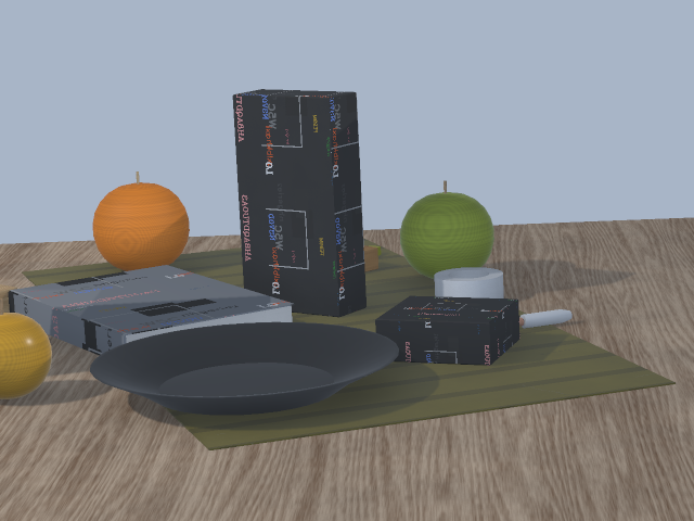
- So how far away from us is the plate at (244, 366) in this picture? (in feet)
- 4.5 feet from the camera.
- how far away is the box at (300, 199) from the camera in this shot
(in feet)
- Depth: 5 feet.
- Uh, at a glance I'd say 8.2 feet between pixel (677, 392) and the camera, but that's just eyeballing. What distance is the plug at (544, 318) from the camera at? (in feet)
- 4.8 feet, roughly.
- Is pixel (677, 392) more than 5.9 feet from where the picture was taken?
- no
